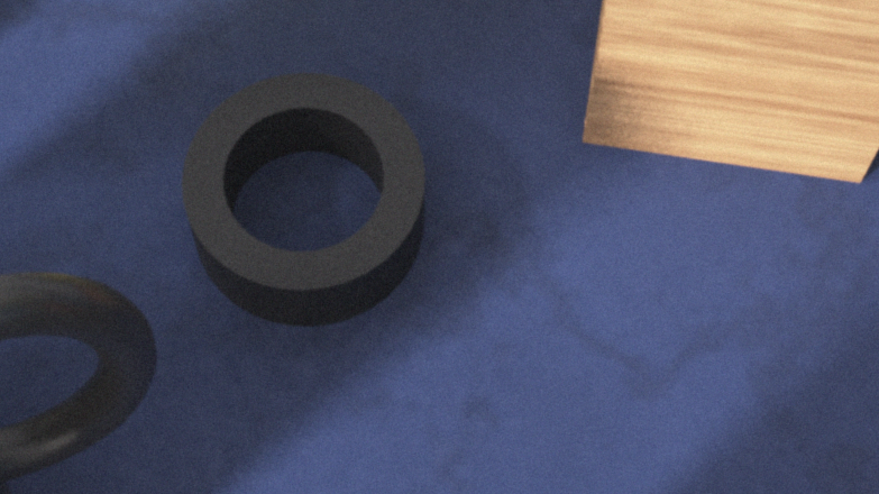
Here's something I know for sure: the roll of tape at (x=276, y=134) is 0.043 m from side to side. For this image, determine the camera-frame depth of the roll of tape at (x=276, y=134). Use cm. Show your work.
True size ~ 4.3 cm (given)
Edge pixels: (183, 199), (423, 199)
Size in pixels = 423 - 183 = 240 px
Focal length ~ 1690 px
Distance from the camera = focal length * true size / size in pixels = 1690 * 4.3 / 240 = 30.3 cm
